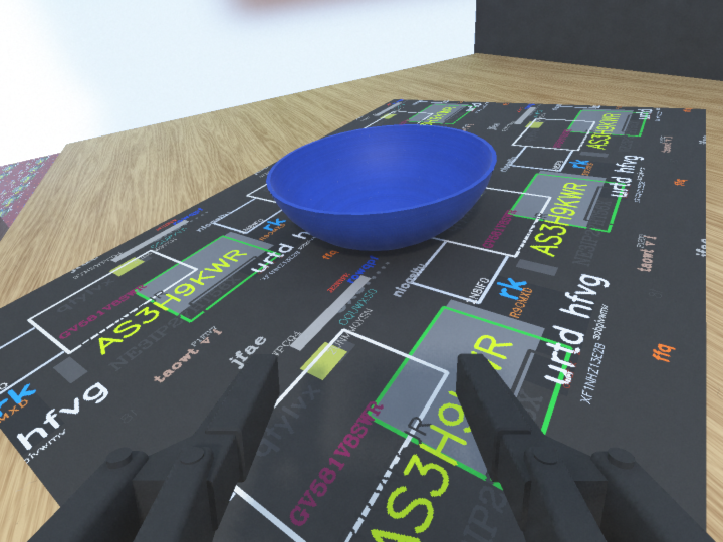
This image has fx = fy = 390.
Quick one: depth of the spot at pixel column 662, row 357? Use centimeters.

19.6 cm

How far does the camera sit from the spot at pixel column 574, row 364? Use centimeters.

19.9 cm

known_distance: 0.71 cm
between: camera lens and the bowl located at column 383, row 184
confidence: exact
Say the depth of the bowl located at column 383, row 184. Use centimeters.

It looks closer to 37.5 cm, so I'd double-check that 0.71 cm.

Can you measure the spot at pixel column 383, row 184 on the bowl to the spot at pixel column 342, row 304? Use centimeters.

16.2 cm

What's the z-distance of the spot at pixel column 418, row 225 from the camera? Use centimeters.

24.7 cm

